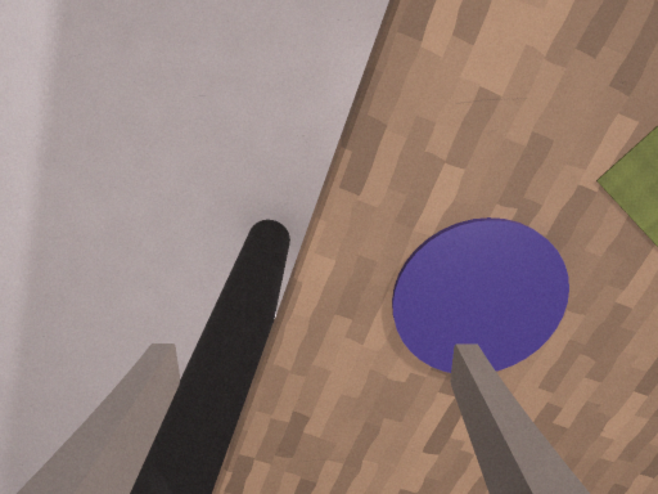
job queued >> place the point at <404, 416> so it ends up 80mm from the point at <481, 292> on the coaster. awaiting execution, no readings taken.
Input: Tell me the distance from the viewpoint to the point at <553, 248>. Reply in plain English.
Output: 211mm from the camera.
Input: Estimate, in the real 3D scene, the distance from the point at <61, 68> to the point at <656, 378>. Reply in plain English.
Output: I'd say 973mm.
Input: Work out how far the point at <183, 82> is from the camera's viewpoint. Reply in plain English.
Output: Its depth is about 827mm.
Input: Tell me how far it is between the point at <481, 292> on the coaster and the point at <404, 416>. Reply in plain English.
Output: Roughly 88mm.
